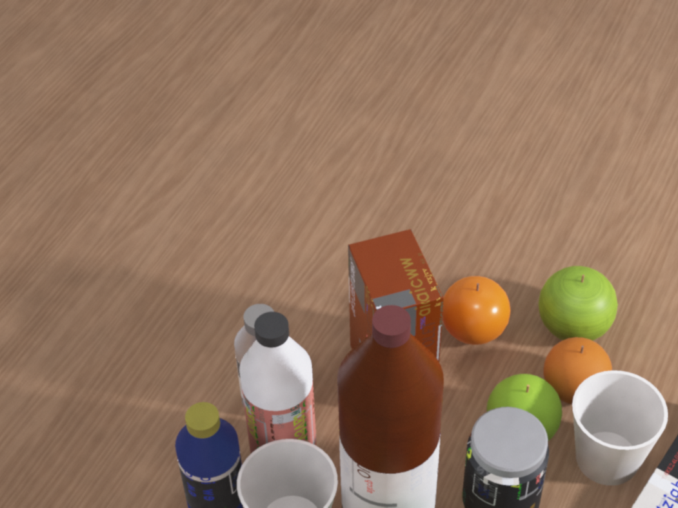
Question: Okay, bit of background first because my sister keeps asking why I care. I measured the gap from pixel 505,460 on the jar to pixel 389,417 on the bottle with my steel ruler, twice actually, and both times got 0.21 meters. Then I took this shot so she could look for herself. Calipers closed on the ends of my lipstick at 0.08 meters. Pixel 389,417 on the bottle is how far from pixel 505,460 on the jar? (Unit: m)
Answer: 0.21 meters

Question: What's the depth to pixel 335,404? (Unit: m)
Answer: 1.662 meters

